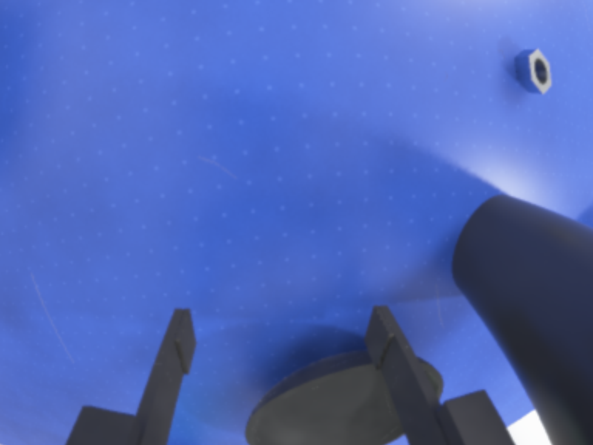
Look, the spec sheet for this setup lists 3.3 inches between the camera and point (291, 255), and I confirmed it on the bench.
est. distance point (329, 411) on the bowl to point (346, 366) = 2.4 inches
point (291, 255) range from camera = 3.3 inches
